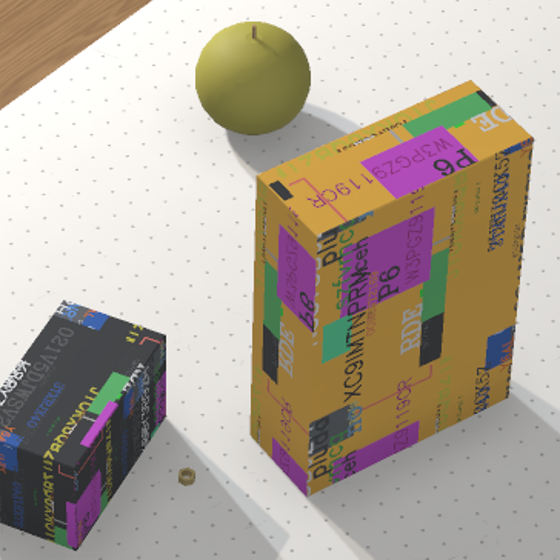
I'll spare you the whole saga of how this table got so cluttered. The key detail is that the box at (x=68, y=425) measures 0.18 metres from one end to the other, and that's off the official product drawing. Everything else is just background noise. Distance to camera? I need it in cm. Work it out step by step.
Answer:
Real size = 18.0 cm (from the question)
Edge pixels: (2, 522), (133, 325)
Size in the image = √((133 - 2)² + (522 - 325)²) = 237 px
Focal length ≈ 3540 px
Depth = focal length × real size / size in the image = 3540 × 18.0 / 237 = 268.9 cm
